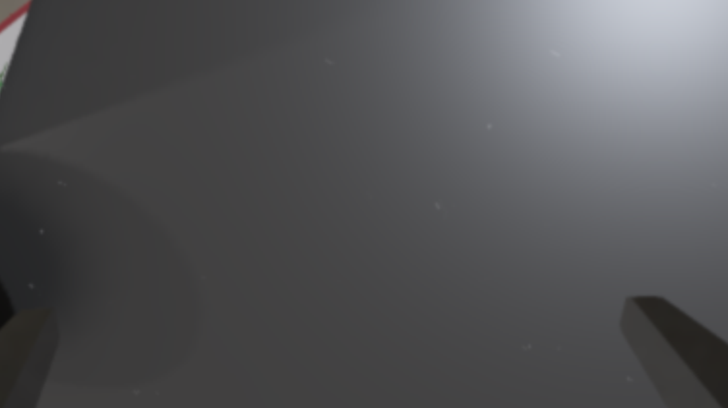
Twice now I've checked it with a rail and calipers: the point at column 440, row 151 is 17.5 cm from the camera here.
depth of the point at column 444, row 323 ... 20.6 cm
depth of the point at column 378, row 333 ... 21.1 cm
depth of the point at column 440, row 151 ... 17.5 cm
